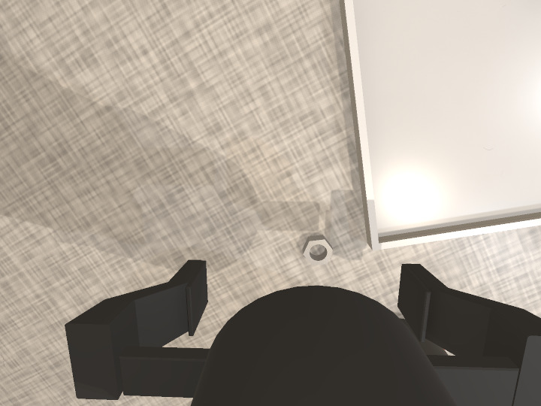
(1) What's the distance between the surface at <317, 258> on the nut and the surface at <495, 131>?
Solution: 12.3 centimeters
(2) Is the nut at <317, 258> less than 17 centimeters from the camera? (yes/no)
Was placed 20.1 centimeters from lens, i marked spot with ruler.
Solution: No
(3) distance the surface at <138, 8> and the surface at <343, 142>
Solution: 13.4 centimeters
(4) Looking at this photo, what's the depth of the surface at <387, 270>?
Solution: 20.7 centimeters
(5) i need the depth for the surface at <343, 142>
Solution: 18.8 centimeters
